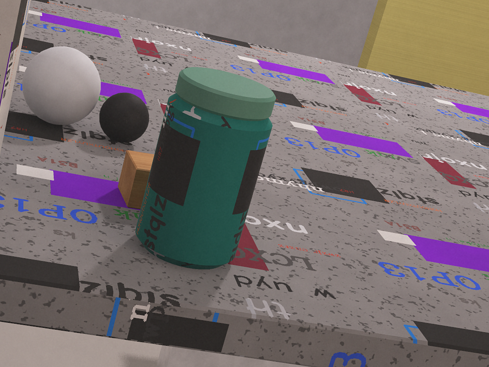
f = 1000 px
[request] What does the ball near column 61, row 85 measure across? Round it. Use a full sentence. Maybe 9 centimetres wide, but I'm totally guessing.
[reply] The true width of the ball near column 61, row 85 is 7 centimetres.
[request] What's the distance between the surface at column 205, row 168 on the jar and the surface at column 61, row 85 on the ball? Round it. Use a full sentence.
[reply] The vector from the surface at column 205, row 168 on the jar to the surface at column 61, row 85 on the ball has a length of 25 centimetres.
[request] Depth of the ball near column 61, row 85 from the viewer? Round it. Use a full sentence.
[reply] The ball near column 61, row 85 sits 83 centimetres from the camera.
